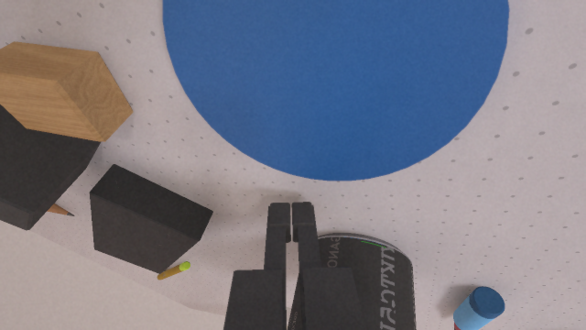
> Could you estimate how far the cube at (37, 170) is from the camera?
Around 12.5 centimetres.
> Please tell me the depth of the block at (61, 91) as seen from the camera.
Around 8.9 centimetres.
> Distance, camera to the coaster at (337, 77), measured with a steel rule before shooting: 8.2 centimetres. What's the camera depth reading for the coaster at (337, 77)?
8.2 centimetres.
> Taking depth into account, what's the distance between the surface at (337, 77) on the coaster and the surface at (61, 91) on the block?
Around 9.2 centimetres.
